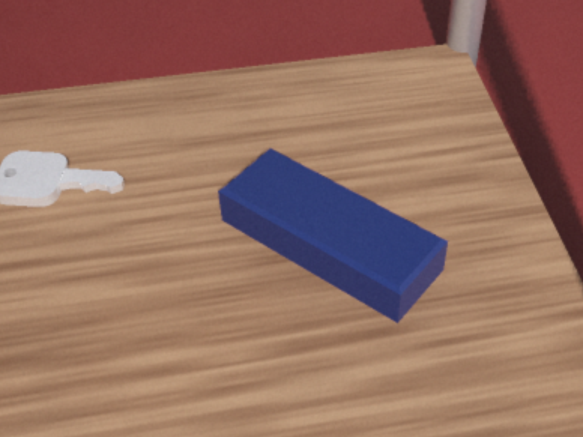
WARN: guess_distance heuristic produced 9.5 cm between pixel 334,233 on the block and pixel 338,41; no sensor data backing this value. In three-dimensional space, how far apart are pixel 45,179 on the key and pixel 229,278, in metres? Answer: 0.067
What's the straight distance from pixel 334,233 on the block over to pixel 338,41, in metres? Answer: 0.125
